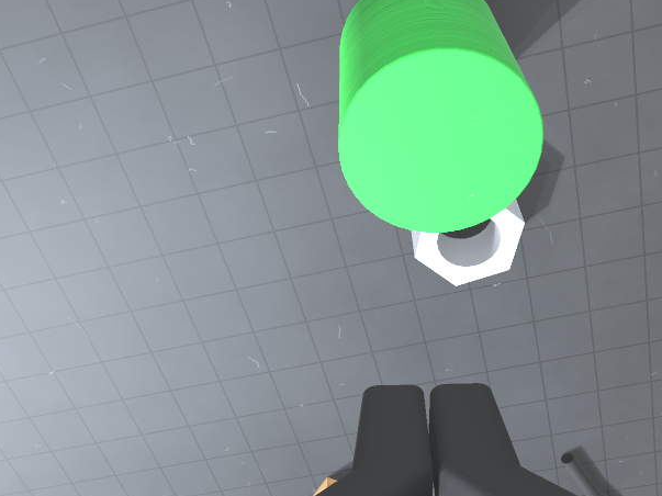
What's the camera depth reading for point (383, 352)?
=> 36.8 cm.
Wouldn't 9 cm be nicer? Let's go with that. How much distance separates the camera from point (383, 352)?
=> 36.8 cm.
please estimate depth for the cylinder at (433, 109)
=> 21.7 cm.
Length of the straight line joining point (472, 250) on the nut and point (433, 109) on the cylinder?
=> 11.9 cm.
